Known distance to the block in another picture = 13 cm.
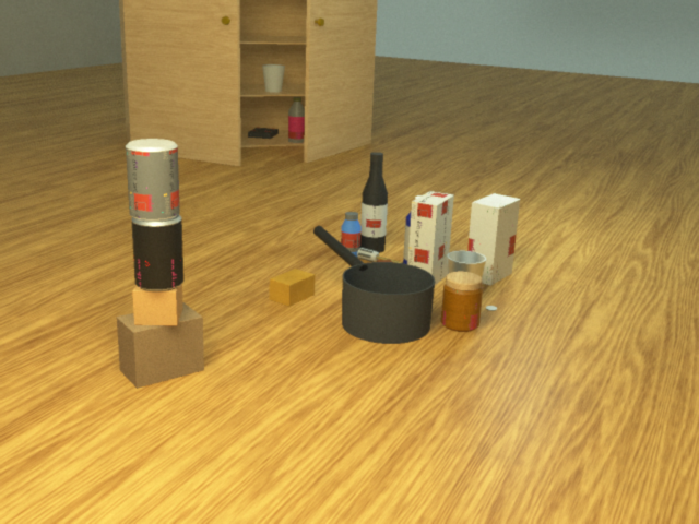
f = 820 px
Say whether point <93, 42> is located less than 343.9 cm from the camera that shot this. no
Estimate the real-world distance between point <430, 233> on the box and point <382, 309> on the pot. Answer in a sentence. I'd say 30.2 cm.
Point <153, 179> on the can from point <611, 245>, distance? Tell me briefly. Approximately 127.5 cm.
